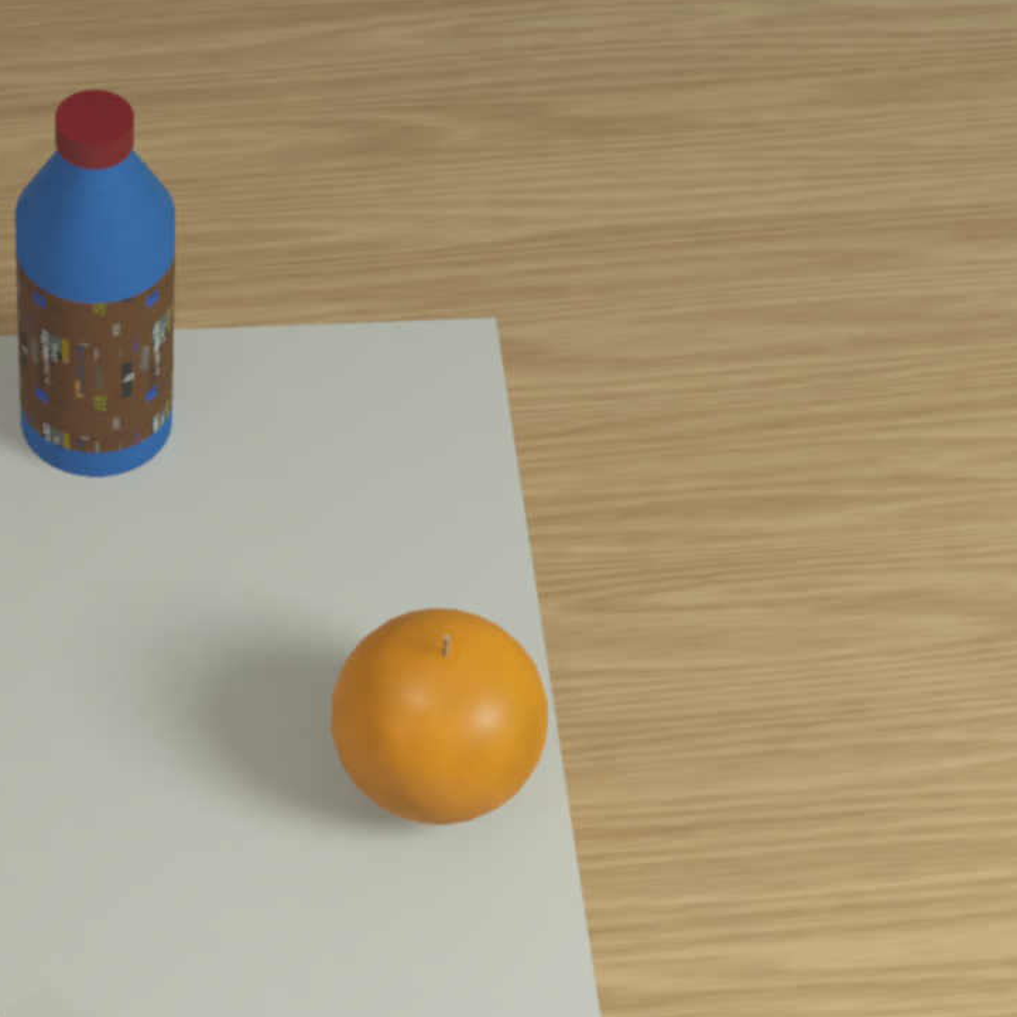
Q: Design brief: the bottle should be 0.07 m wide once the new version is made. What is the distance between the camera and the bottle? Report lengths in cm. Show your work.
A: Actual size ≈ 6.1 cm
Opposite edges: (17, 283), (174, 283)
Apparent size = 174 − 17 = 157 px
Focal length ≈ 4090 px
Depth = focal length × actual size ÷ apparent size = 4090 × 6.1 ÷ 157 = 158.9 cm
